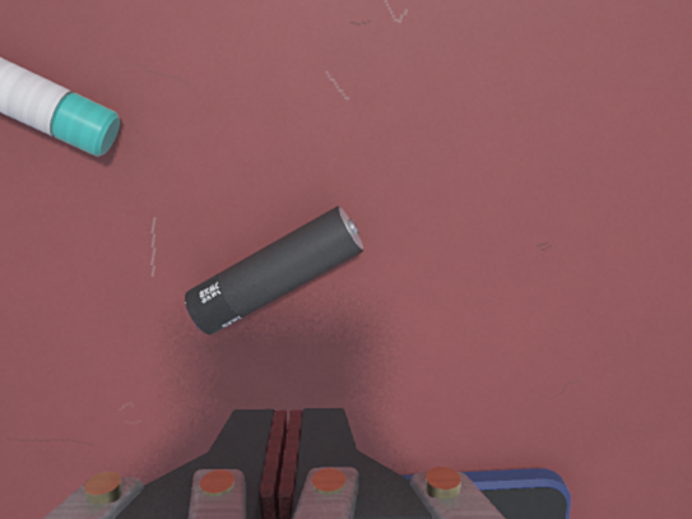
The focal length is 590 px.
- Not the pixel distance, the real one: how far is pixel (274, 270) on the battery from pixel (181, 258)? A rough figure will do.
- about 3 centimeters
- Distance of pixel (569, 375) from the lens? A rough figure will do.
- about 19 centimeters
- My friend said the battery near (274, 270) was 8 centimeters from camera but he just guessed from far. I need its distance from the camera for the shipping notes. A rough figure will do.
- about 16 centimeters
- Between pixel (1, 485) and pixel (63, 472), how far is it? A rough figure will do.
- about 2 centimeters
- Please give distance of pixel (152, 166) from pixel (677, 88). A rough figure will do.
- about 14 centimeters
